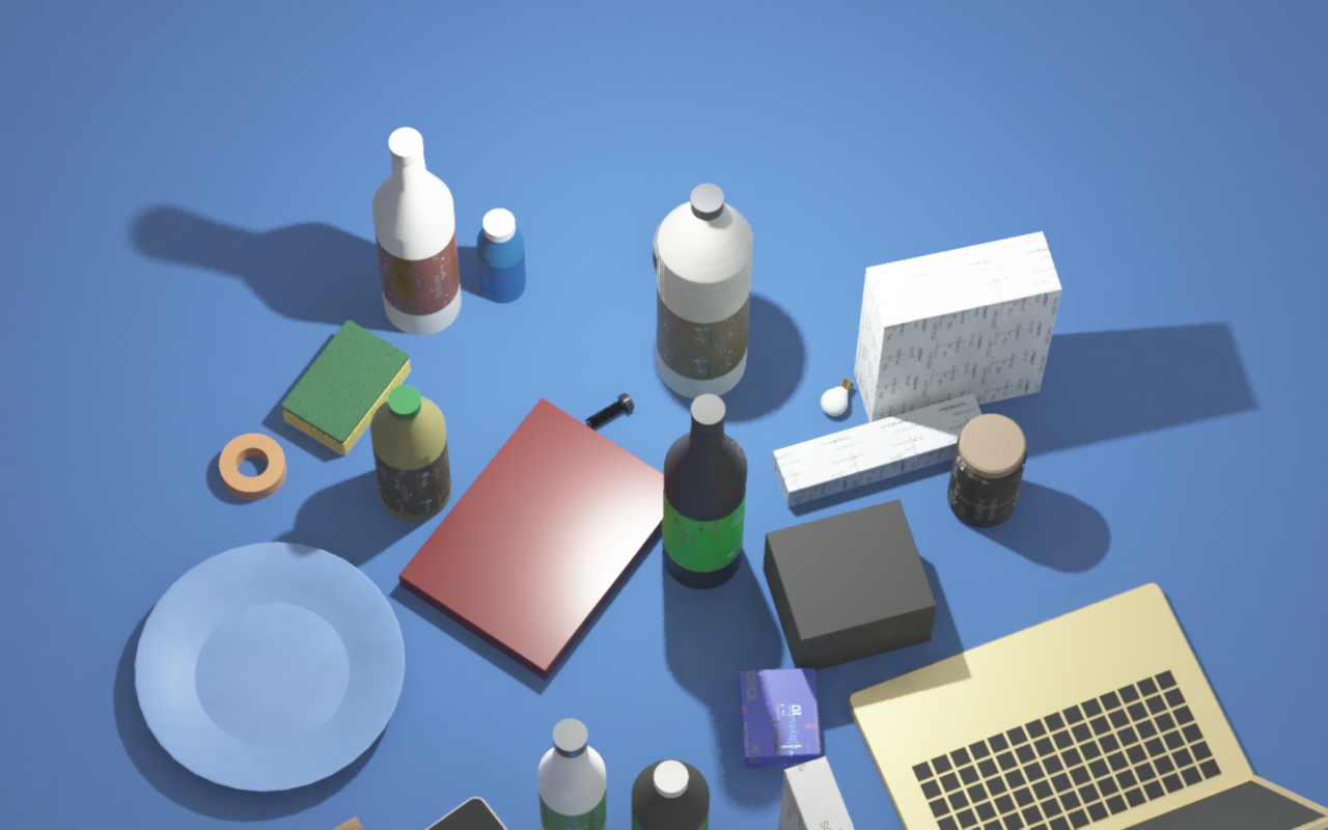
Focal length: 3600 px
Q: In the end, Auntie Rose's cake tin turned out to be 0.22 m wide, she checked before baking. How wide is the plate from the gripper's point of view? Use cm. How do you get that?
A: Distance from the camera ≈ 333.7 cm
Edge pixels: (135, 667), (404, 667)
Apparent size = 404 - 135 = 269 px
Real size = distance from the camera × apparent size / focal length = 333.7 × 269 / 3600 = 24.9 cm
